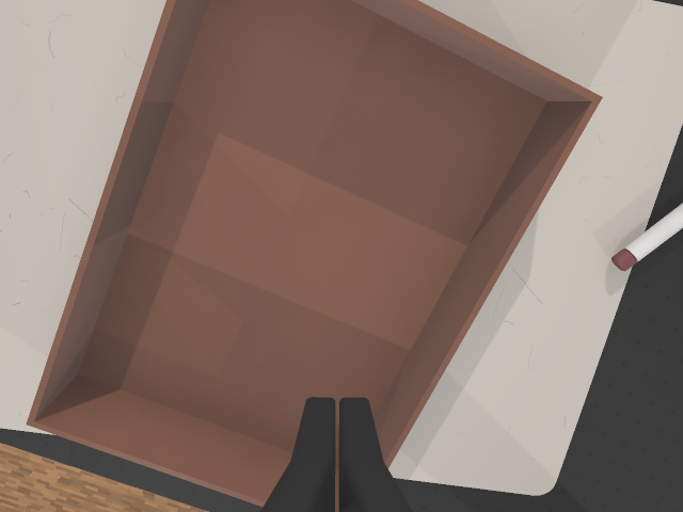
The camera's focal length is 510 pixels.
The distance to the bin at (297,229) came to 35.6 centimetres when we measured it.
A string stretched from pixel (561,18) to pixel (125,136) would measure 27.5 centimetres.
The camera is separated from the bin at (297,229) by 35.6 centimetres.
